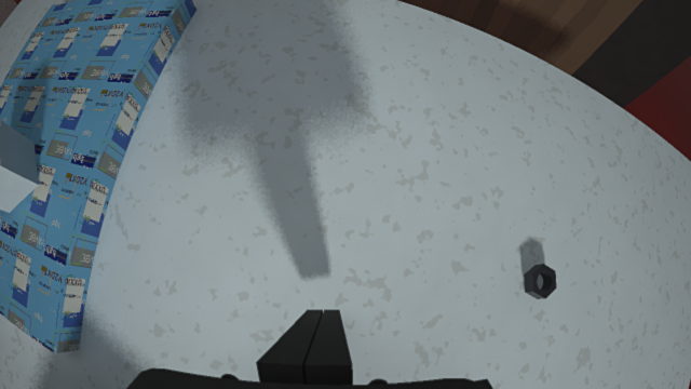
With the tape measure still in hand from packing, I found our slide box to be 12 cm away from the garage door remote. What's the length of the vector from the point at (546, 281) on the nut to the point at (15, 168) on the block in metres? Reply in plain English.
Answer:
My estimate is 0.289 m.
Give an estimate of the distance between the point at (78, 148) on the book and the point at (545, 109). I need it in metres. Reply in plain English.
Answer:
I get 0.282 m.
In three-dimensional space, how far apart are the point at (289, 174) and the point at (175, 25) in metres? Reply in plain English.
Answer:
0.129 m
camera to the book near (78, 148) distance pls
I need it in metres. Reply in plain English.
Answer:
The depth is 0.134 m.
